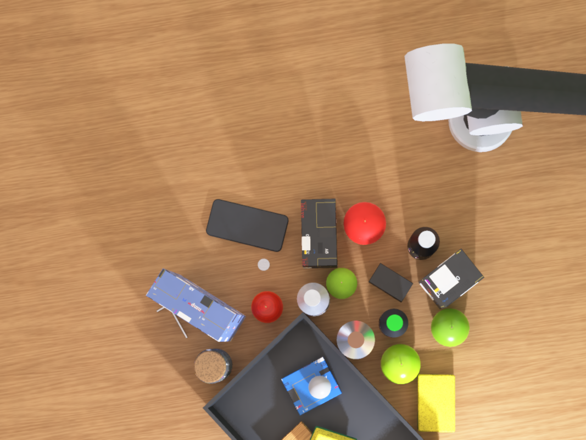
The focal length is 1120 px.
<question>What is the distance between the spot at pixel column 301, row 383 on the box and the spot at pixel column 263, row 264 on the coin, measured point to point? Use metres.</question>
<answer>Around 0.24 metres.</answer>
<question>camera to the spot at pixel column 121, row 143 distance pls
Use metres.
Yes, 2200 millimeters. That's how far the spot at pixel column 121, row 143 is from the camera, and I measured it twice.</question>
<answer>2.2 metres.</answer>
